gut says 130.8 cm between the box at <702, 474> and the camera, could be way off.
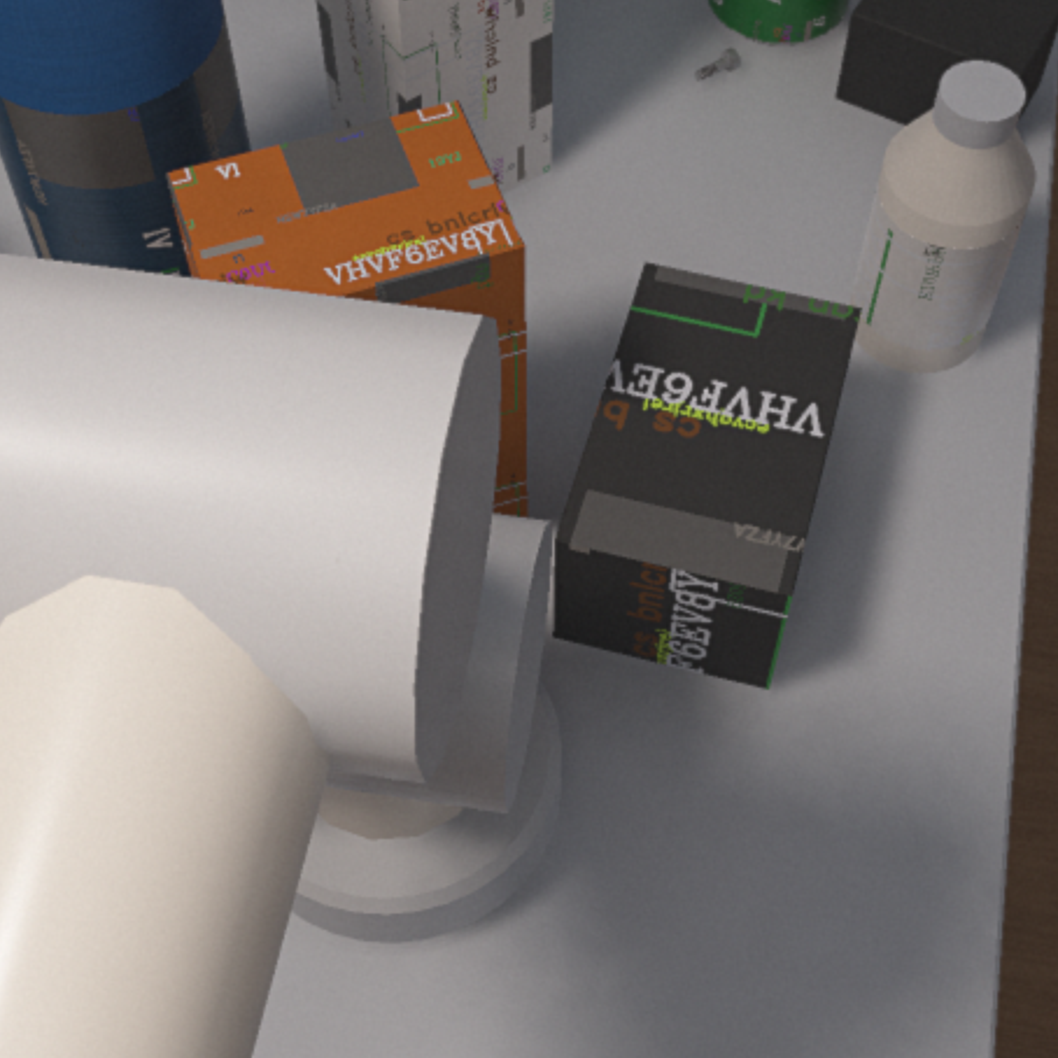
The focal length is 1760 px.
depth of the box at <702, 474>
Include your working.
Actual size: about 14.3 cm
Endpoints: (651, 661), (742, 283)
Size in the image = sqrt((742 - 651)^2 + (661 - 283)^2) = 389 px
Depth = focal length * actual size / size in the image = 1760 * 14.3 / 389 = 64.7 cm
